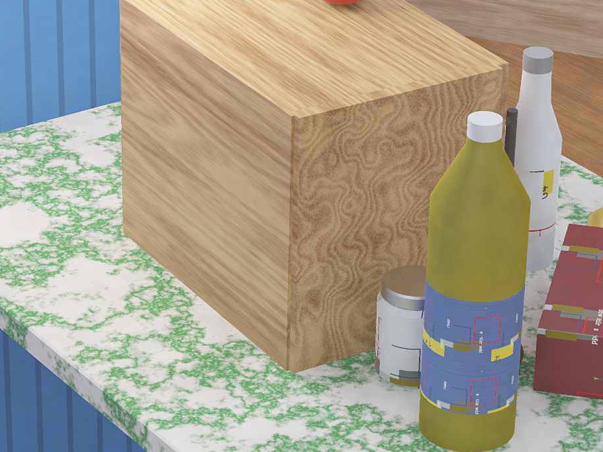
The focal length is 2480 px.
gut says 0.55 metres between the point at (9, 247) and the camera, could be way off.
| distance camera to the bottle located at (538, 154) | 2.47 metres |
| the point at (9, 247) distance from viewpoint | 2.56 metres |
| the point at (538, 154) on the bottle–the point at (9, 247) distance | 0.55 metres |
